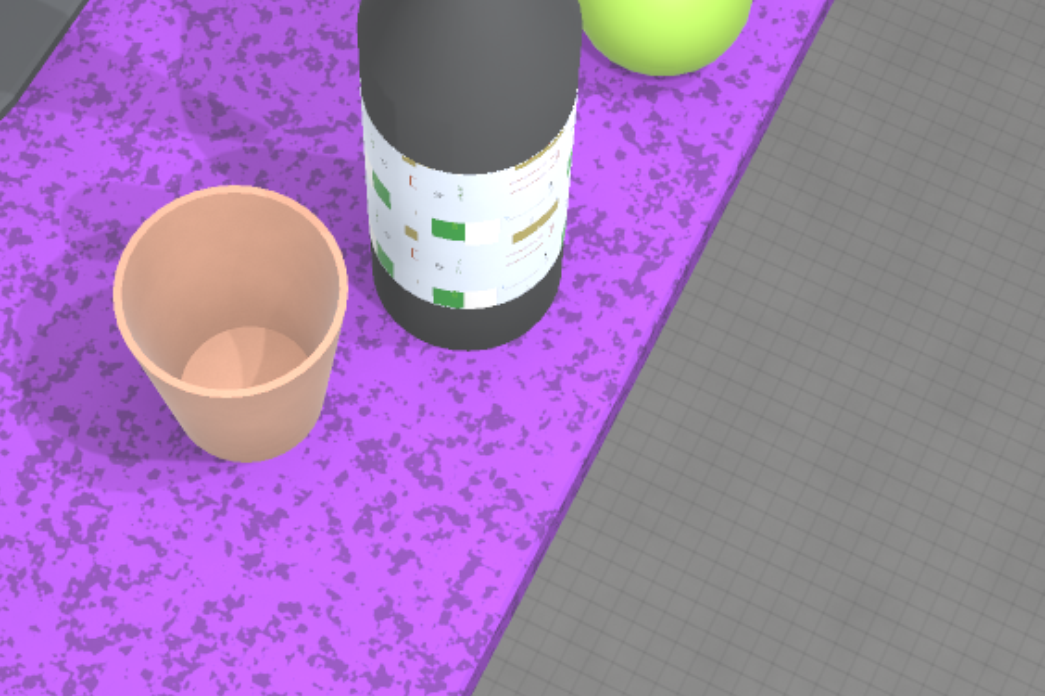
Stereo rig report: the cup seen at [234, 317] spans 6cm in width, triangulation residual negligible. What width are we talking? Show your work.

Actual size ≈ 6.0 cm (your figure)
There's nothing to calculate: the width is 6.0 cm.
